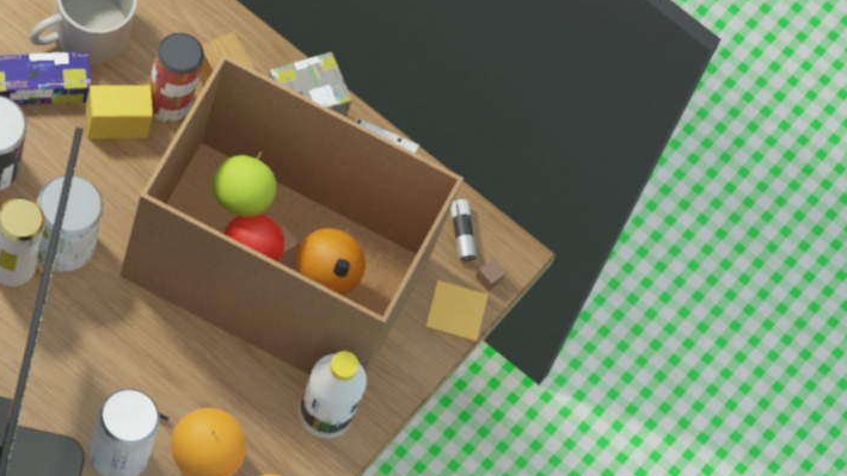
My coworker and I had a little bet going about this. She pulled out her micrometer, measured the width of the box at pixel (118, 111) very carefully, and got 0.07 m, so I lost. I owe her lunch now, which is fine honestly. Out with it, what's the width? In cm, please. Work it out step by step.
Real span = 7.0 cm (given)
No estimate is needed, so the answer is 7.0 cm.
